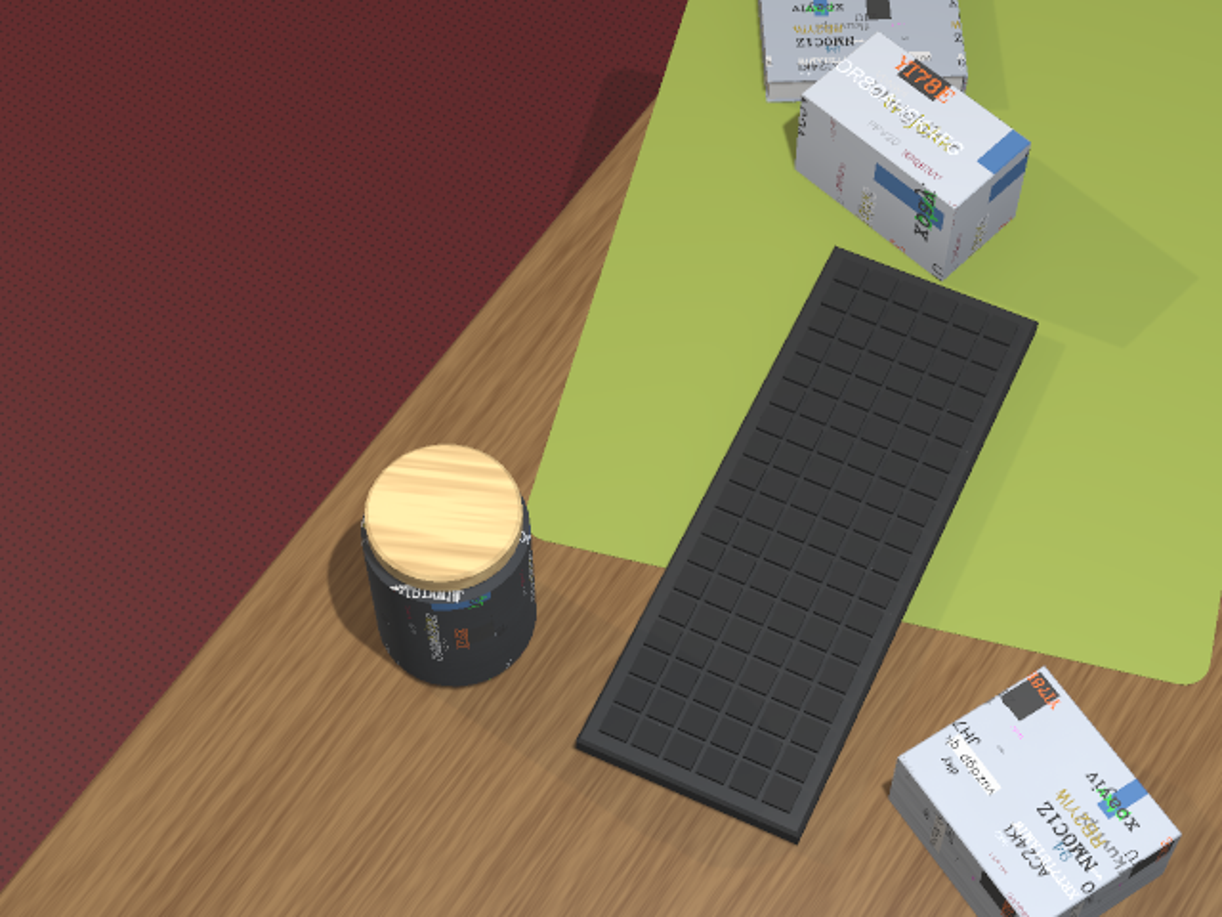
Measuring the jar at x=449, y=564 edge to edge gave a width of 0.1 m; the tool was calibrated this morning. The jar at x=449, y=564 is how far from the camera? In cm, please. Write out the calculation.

Physical span ≈ 10.0 cm (from the question)
Endpoints: (369, 578), (531, 551)
Span in pixels = √((531 − 369)² + (578 − 551)²) = 164 px
Focal length ≈ 2520 px
Depth = focal length × physical span ÷ span in pixels = 2520 × 10.0 ÷ 164 = 153.7 cm
